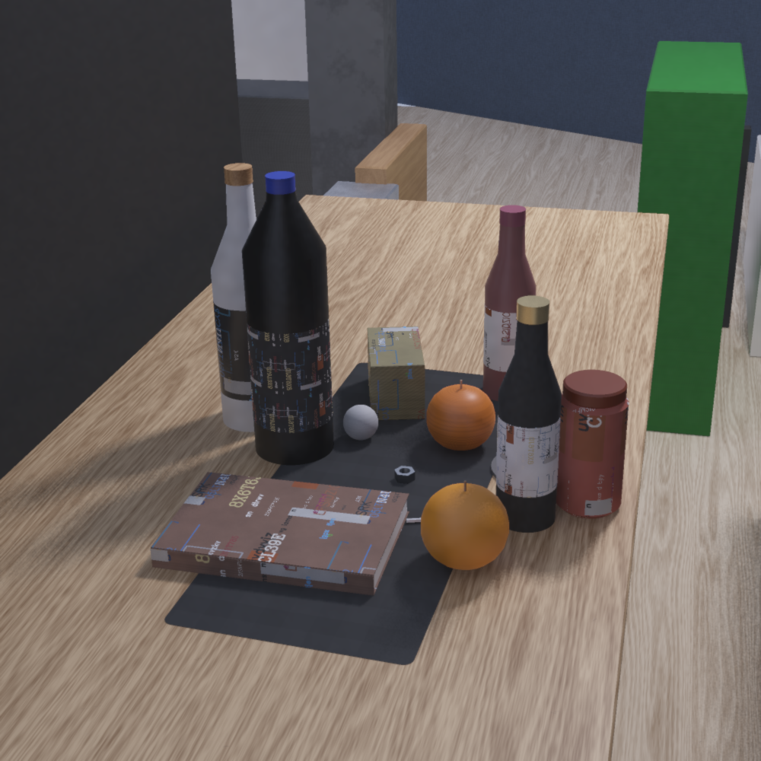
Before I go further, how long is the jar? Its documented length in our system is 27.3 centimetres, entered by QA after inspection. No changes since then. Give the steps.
Actual span = 27.3 cm (from the question)
Answer: 27.3 cm
